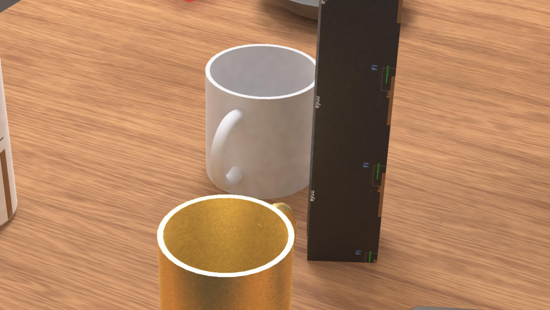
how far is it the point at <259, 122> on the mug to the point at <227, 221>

About 139 mm.

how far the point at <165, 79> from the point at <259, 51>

About 147 mm.

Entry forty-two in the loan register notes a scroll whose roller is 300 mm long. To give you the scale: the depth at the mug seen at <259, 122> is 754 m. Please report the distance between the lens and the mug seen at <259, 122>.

That 754 m doesn't fit this picture. I'd estimate 754 mm.

